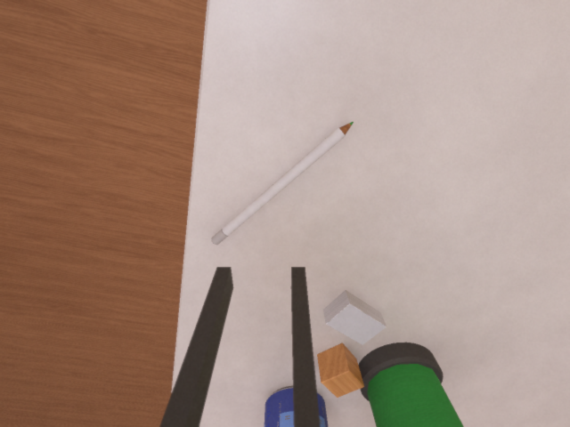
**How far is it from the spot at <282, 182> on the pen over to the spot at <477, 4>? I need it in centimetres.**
15.9

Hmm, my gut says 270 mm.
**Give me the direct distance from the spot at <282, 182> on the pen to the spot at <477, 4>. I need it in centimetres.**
15.9

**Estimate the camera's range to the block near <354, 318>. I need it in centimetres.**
24.4

